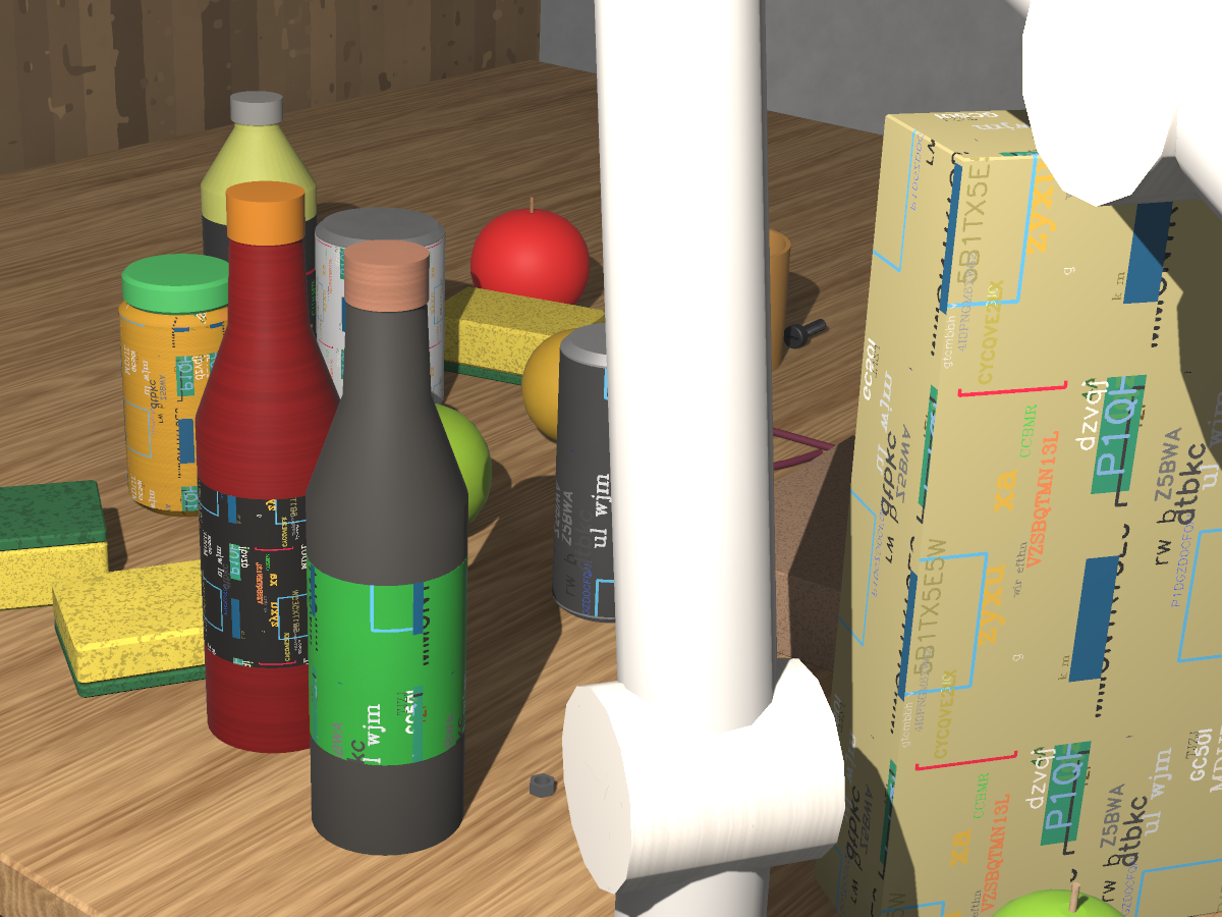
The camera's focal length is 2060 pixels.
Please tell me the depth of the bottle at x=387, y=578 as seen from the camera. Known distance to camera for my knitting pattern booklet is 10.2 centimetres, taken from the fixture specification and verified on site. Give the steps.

Physical size ≈ 5.8 cm
Edge pixels: (307, 547), (466, 547)
Apparent size = 466 - 307 = 159 px
Distance from the camera = focal length · physical size / apparent size = 2060 · 5.8 / 159 = 75.1 cm
